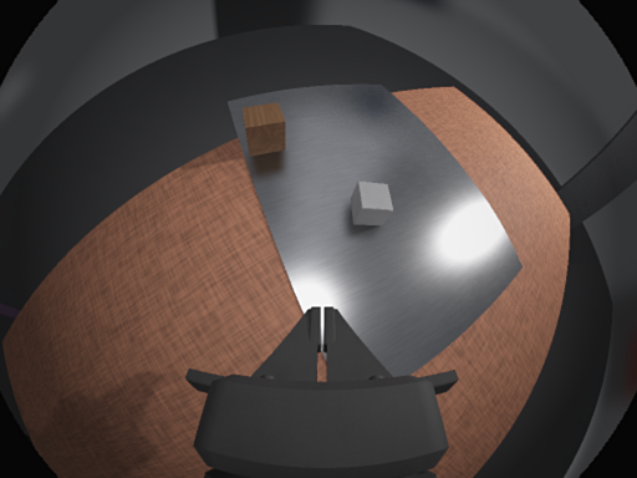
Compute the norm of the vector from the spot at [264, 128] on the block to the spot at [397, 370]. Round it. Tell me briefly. About 0.28 metres, straight-line.
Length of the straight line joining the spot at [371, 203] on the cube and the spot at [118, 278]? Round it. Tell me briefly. 0.28 metres
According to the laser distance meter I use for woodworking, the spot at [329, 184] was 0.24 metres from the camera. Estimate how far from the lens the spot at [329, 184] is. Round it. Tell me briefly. According to the information above, 0.24 metres.
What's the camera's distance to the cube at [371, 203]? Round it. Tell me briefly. Depth: 0.2 metres.
